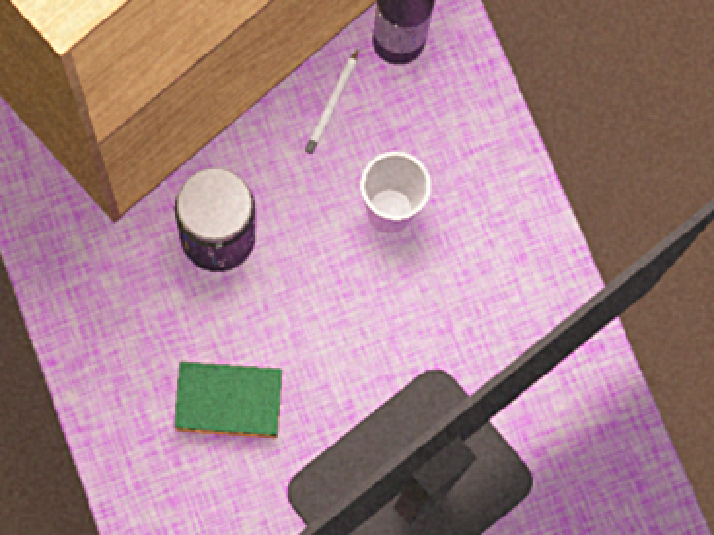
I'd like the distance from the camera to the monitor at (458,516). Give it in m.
roughly 1.96 meters

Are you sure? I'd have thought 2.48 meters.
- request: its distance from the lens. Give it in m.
roughly 1.96 meters

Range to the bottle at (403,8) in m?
roughly 1.93 meters

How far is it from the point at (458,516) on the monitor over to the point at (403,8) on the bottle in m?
roughly 0.53 meters

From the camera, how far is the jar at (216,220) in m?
roughly 1.89 meters

